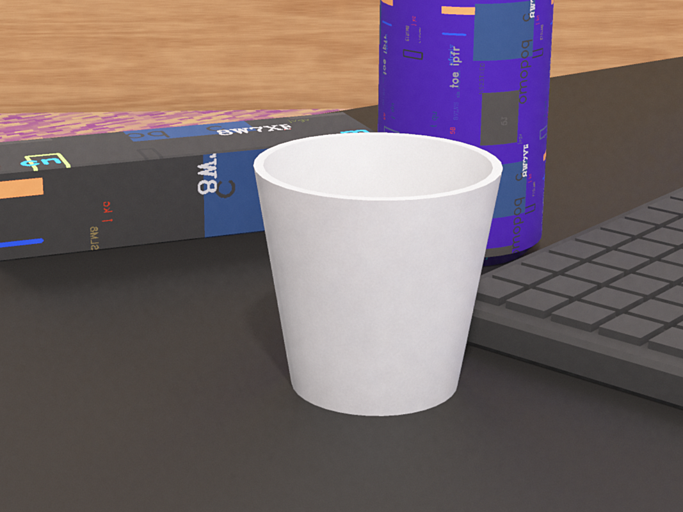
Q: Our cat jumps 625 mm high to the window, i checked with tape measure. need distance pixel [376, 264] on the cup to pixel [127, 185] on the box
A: about 202 mm
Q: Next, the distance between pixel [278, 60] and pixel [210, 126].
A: about 2735 mm
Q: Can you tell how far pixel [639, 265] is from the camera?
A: about 602 mm
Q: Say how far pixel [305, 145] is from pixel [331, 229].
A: about 64 mm
